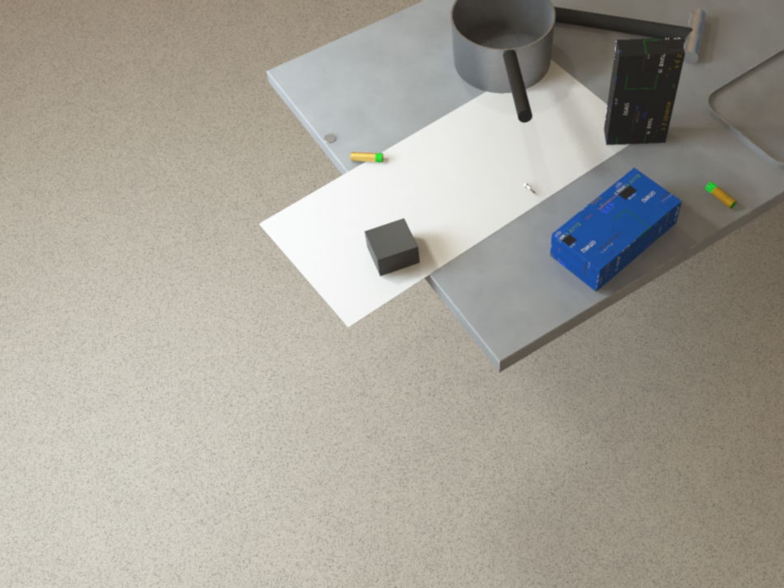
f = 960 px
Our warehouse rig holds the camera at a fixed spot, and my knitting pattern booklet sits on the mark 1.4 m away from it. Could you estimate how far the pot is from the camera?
1.67 m
